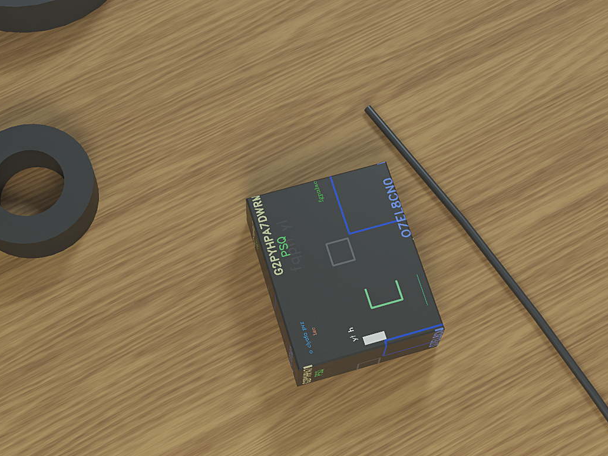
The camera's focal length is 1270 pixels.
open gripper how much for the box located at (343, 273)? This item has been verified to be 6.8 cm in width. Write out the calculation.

Real span ~ 6.8 cm (your figure)
So the width is 6.8 cm.
